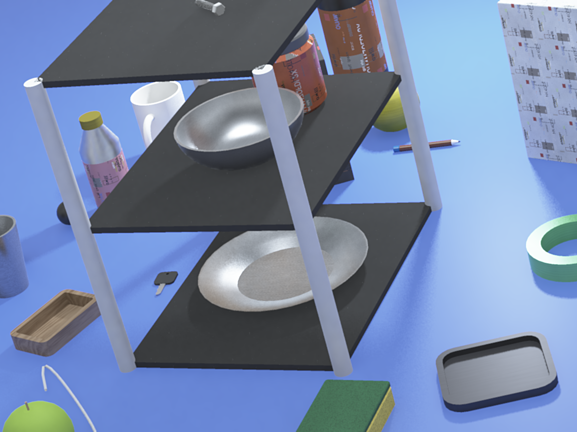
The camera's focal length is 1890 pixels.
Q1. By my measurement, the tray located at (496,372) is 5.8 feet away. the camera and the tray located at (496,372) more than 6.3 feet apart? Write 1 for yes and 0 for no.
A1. 0

